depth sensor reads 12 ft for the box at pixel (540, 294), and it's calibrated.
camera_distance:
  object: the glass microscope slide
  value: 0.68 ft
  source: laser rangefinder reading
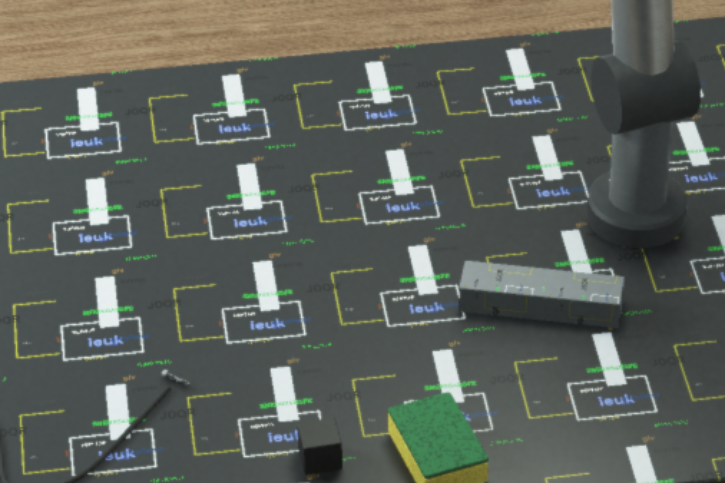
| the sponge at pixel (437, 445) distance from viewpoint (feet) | 11 |
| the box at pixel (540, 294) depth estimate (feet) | 12 |
